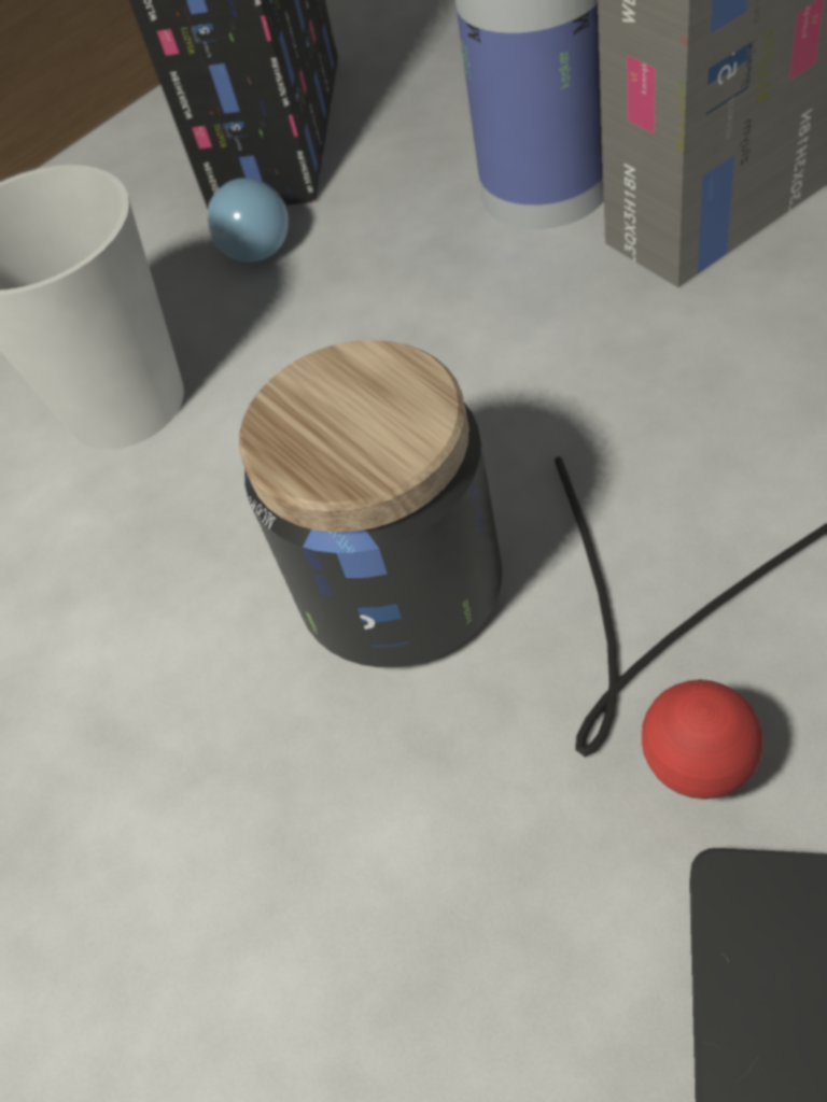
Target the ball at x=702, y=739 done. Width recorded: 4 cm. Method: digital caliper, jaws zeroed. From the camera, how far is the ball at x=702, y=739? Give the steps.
Physical span = 4.0 cm (your figure)
Opposite edges: (641, 739), (762, 739)
Apparent span = 762 − 641 = 121 px
Focal length ≈ 1080 px
Distance = focal length × physical span ÷ apparent span = 1080 × 4.0 ÷ 121 = 35.7 cm
